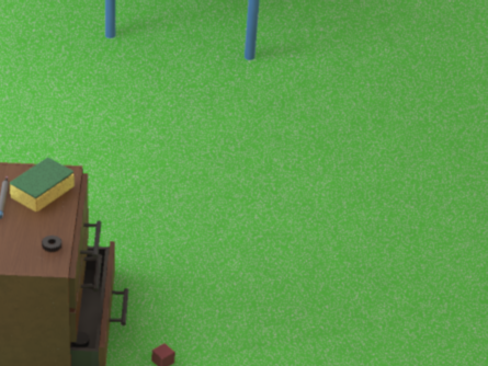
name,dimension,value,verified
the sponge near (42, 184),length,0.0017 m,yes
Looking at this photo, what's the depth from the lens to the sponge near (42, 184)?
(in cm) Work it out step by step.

0.0017 m can't be right, so I'll go by the picture.
Real size ≈ 12.1 cm
Edge pixels: (18, 200), (67, 167)
Size in pixels = sqrt((67 - 18)^2 + (200 - 167)^2) = 59 px
Focal length ≈ 1430 px
Depth = focal length * real size / size in pixels = 1430 * 12.1 / 59 = 293.3 cm
